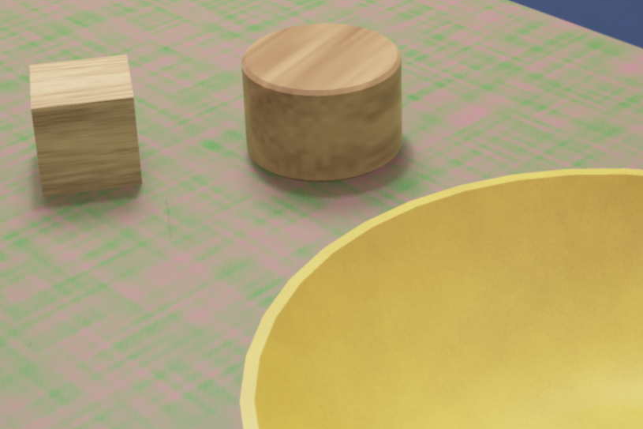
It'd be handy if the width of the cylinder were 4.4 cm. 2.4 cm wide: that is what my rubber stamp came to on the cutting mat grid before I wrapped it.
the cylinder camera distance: 45.8 cm.
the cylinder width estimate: 5 cm.
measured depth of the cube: 45.9 cm.
